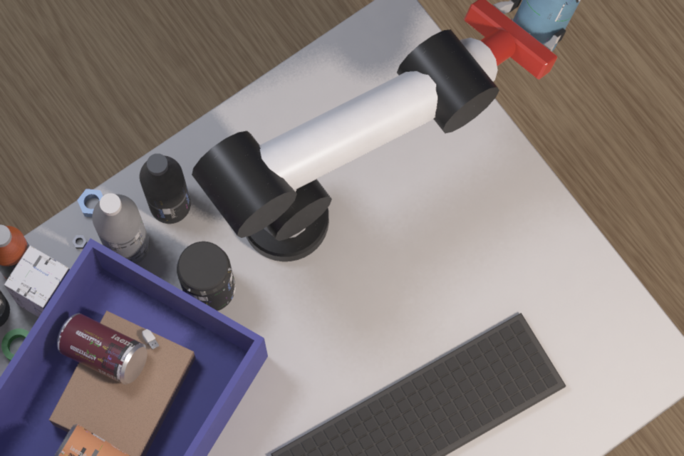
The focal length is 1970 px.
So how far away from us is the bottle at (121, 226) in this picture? 2.87 m
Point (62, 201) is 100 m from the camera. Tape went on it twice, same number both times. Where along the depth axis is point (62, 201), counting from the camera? Roughly 3.86 m. The 100 m figure must have the wrong number or unit.
